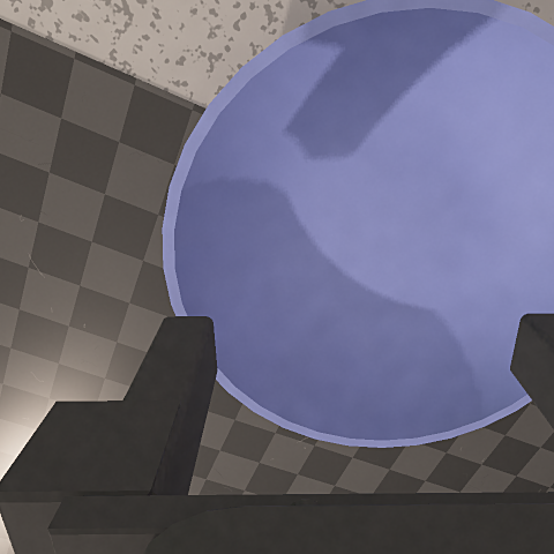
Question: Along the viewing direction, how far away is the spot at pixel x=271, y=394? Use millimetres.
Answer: 145

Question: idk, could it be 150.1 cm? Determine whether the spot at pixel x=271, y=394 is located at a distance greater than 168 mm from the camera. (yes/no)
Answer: No.

